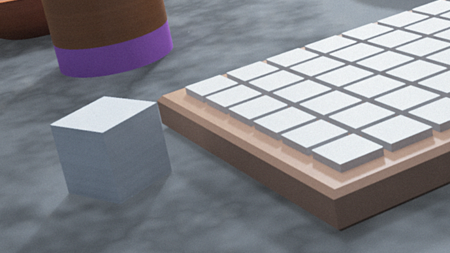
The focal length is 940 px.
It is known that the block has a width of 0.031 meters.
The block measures 0.031 meters across.
